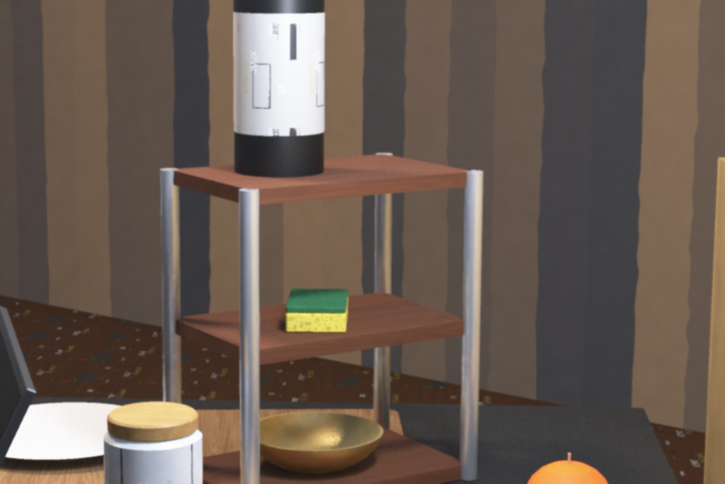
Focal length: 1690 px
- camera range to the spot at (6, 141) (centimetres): 554
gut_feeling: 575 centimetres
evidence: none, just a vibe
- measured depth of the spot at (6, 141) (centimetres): 554
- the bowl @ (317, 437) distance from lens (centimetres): 177
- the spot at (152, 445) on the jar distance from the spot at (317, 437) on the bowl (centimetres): 37
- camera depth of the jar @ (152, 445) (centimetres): 142
